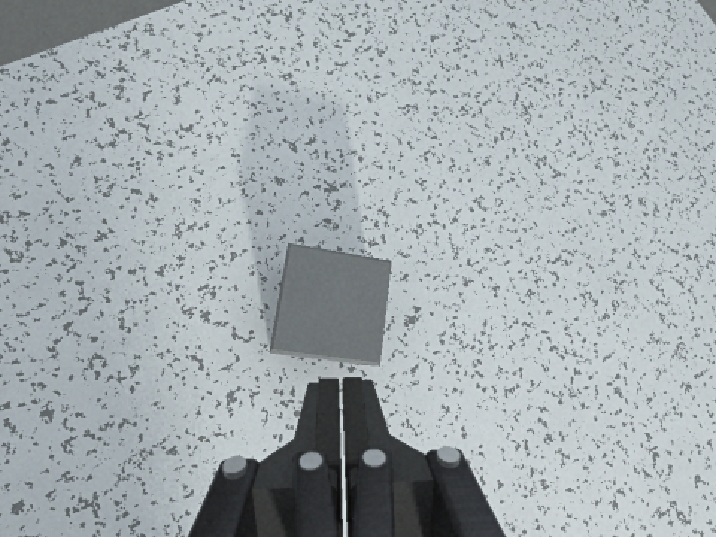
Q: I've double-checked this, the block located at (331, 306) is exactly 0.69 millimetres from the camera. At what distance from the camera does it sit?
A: That 0.69 millimetres doesn't fit this picture. I'd estimate 183 millimetres.
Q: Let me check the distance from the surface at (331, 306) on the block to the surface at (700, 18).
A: ~387 millimetres
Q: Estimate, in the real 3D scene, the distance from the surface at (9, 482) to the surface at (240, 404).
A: It's about 104 millimetres.
